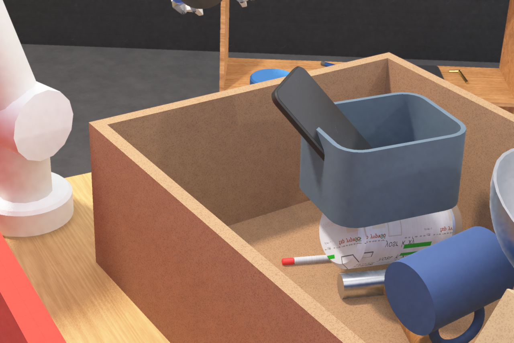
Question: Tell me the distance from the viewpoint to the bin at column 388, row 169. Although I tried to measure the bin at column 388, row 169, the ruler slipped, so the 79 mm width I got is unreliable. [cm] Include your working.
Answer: Actual size ≈ 16.9 cm
Edges: (300, 172), (464, 146)
Apparent size = √((464 − 300)² + (172 − 146)²) = 166 px
Focal length ≈ 1000 px
Depth = focal length × actual size ÷ apparent size = 1000 × 16.9 ÷ 166 = 101.8 cm
